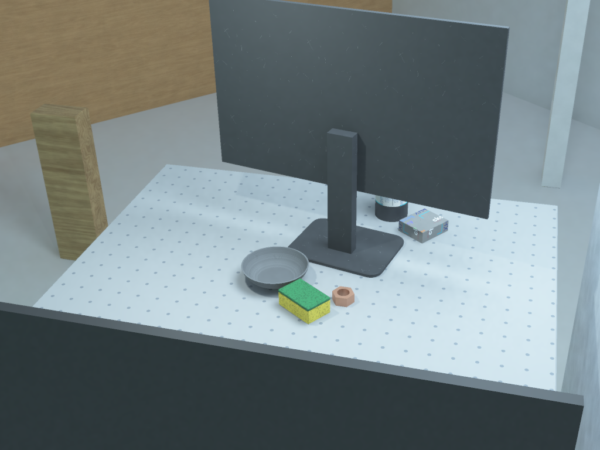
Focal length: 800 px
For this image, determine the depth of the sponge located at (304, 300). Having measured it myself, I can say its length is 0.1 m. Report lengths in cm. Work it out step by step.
Real span = 10.0 cm (your figure)
Edge pixels: (284, 286), (325, 315)
Span in pixels = sqrt((325 - 284)**2 + (315 - 286)**2) = 50 px
Depth = focal length * real span / span in pixels = 800 * 10.0 / 50 = 160.0 cm
